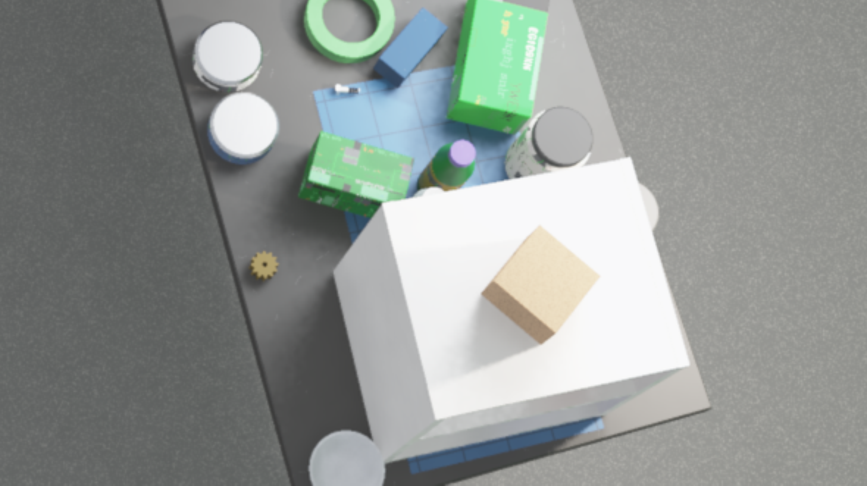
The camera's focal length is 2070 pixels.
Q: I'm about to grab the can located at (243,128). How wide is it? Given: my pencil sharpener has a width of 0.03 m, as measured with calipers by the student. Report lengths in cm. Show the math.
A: Depth ≈ 252.7 cm
Endpoints: (207, 128), (278, 128)
Apparent size = 278 − 207 = 71 px
True size = depth × apparent size / focal length = 252.7 × 71 / 2070 = 8.7 cm
